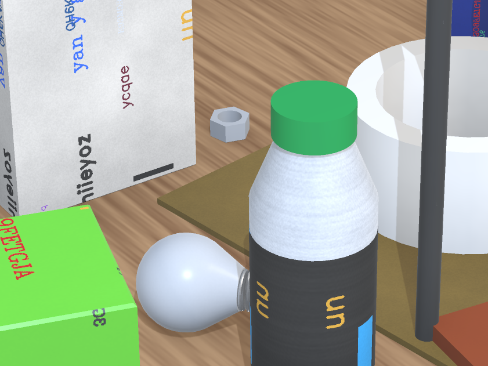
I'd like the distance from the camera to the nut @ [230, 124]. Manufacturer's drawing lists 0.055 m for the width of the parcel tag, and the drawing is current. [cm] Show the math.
Physical size ≈ 1.7 cm
Opposite edges: (210, 124), (249, 124)
Size in pixels = 249 - 210 = 39 px
Focal length ≈ 2250 px
Depth = focal length * physical size / size in pixels = 2250 * 1.7 / 39 = 98.1 cm
